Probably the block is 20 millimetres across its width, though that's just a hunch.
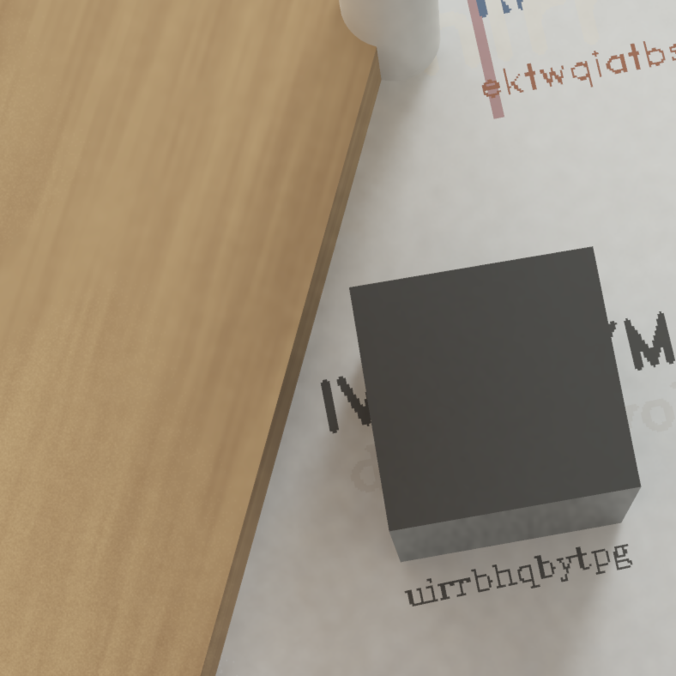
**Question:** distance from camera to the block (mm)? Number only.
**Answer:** 252

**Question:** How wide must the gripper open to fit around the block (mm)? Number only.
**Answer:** 36

